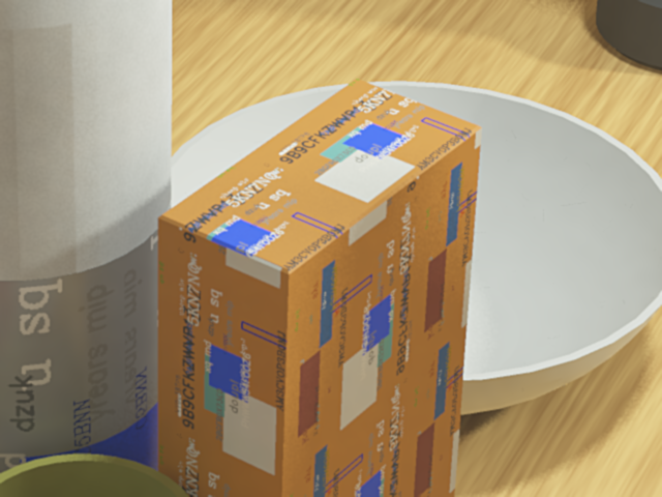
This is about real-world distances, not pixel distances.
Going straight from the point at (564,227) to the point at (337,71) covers 16.3cm.
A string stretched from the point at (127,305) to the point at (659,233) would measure 27.7cm.
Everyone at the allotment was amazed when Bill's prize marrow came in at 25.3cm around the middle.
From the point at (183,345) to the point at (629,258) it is 29.3cm.
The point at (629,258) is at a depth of 101.6cm.
